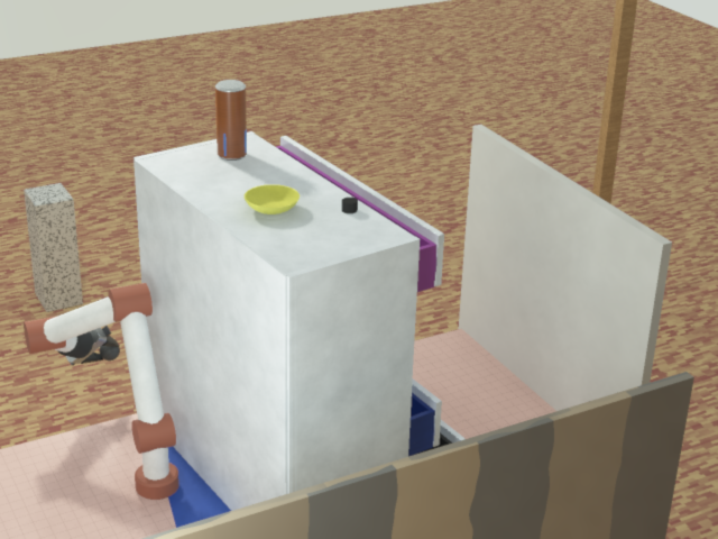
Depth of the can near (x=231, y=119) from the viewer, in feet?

7.2

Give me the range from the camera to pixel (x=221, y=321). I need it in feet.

6.8

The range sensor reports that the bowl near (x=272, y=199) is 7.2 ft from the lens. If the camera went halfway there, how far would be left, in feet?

3.6

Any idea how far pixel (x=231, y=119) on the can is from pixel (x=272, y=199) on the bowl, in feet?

0.7

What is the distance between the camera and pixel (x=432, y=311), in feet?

15

